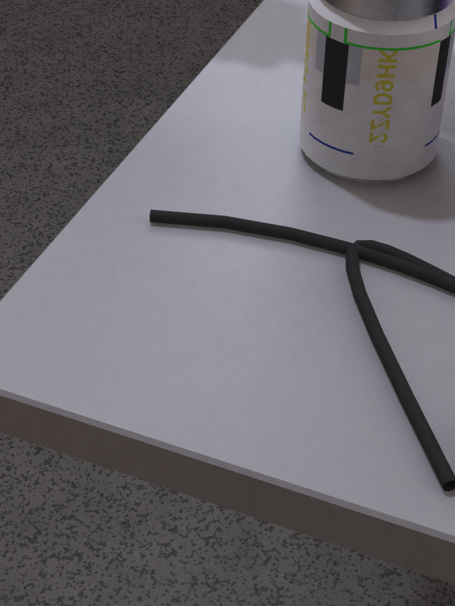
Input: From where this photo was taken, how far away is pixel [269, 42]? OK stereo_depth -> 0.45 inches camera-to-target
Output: I think there's been a mix-up: it looks like 31.1 inches, not 0.45 inches.
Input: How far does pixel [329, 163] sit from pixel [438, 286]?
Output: 4.3 inches
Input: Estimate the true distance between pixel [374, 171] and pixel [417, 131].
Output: 1.3 inches
